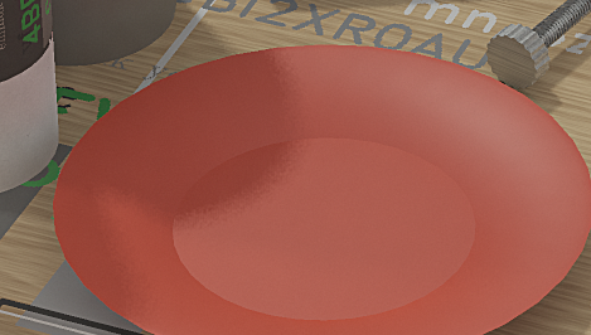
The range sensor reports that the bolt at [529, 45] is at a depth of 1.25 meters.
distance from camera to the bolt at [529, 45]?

1.25 meters

